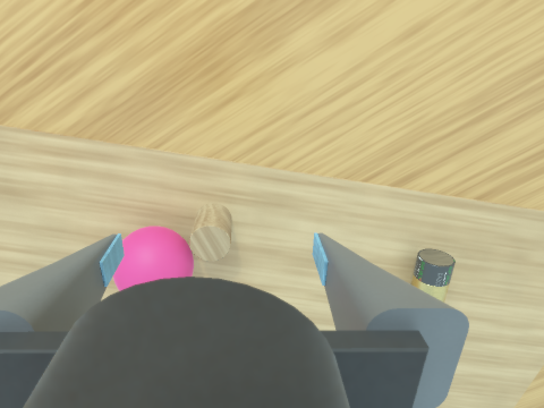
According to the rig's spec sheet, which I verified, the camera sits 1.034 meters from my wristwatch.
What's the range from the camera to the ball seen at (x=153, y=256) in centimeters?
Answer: ~22.8 cm.
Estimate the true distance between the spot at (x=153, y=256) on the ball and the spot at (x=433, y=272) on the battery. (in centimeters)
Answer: ~20.3 cm.
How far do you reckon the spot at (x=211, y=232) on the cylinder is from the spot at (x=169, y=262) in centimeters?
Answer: ~3.3 cm.
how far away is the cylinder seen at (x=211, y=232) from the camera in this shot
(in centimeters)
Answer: ~23.6 cm.
